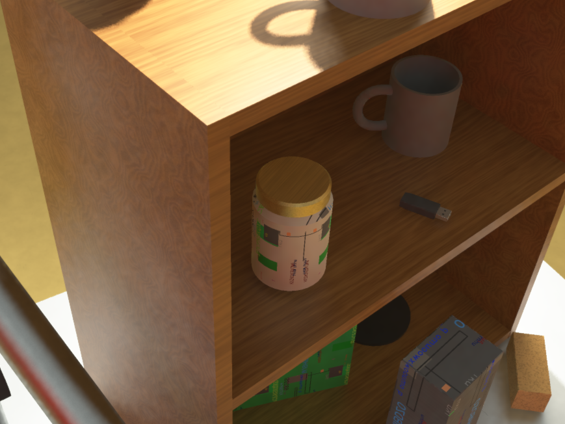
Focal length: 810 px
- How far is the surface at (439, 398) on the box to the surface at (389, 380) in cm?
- About 19 cm, straight-line.
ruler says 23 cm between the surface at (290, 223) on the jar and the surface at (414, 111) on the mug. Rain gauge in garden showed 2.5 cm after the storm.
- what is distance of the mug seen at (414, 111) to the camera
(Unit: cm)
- The depth is 80 cm.
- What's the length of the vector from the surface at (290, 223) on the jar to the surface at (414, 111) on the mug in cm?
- 23 cm, as you mentioned.
